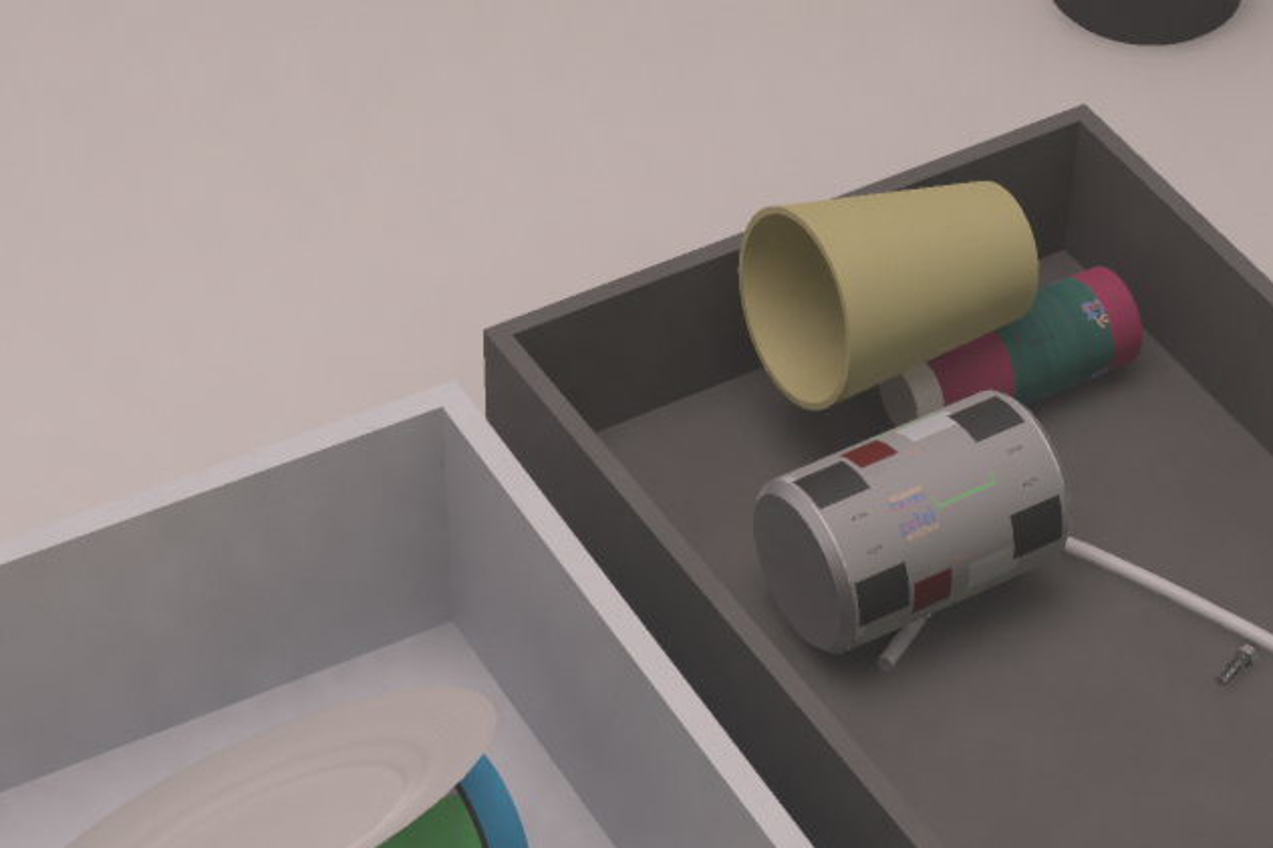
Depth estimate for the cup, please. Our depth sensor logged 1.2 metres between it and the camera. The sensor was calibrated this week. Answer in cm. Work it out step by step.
Distance ≈ 120.0 cm (given)
No estimate is needed, so the answer is 120.0 cm.
